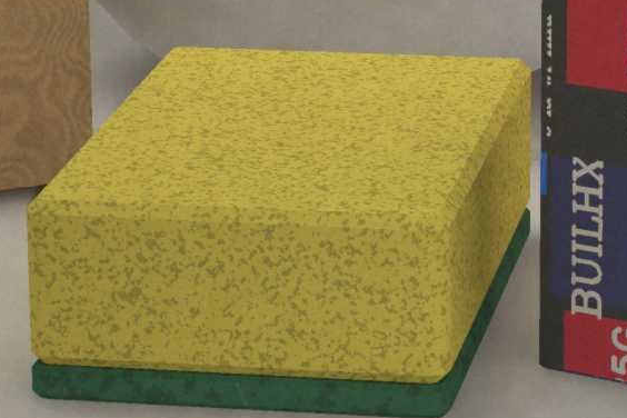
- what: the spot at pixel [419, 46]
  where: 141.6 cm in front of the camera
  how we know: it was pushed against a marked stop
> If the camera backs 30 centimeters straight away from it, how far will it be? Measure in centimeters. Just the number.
171.6
